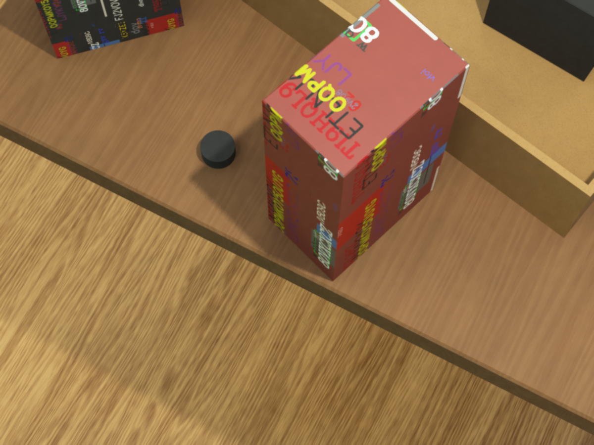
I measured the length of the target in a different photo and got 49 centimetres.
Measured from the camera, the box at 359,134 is 61.5 centimetres away.
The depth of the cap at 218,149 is 79.4 centimetres.
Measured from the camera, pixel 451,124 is 69.9 centimetres away.
